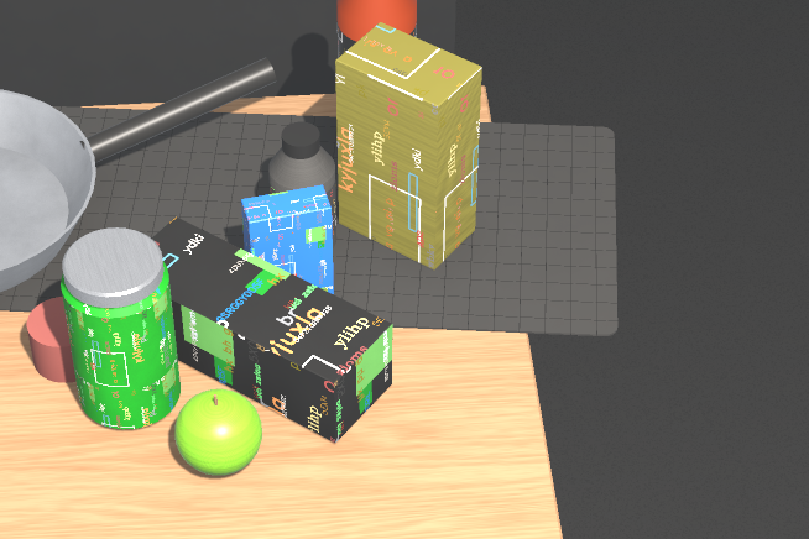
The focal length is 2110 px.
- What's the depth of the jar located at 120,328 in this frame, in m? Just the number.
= 1.51
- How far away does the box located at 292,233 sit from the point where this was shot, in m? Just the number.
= 1.63
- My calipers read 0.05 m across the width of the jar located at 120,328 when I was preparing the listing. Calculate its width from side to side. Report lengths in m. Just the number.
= 0.05
